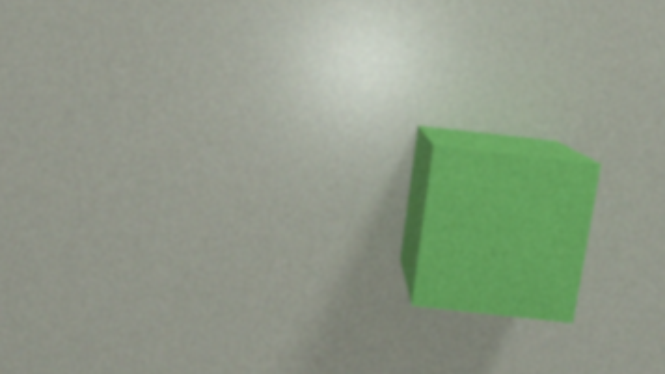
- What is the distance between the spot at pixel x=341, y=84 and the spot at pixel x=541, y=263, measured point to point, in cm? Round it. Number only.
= 7
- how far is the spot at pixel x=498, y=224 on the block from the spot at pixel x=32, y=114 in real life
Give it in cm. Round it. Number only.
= 12
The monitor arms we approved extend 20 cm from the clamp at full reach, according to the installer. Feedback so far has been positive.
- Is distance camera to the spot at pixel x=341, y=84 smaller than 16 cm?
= nope
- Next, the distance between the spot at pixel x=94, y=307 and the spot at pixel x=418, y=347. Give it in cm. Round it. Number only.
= 9
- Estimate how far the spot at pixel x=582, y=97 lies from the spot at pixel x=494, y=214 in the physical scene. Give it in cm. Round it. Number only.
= 5
